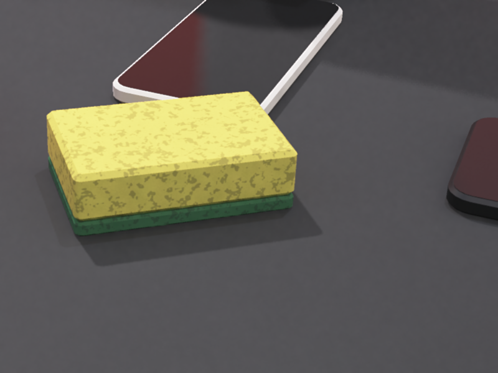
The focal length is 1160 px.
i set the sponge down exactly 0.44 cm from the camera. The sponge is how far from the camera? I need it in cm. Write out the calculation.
0.44 cm can't be right, so I'll go by the picture.
True span ≈ 9.5 cm
Endpoints: (52, 175), (294, 150)
Span in the image = √((294 - 52)² + (175 - 150)²) = 243 px
Distance from the camera = focal length × true span / span in the image = 1160 × 9.5 / 243 = 45.3 cm
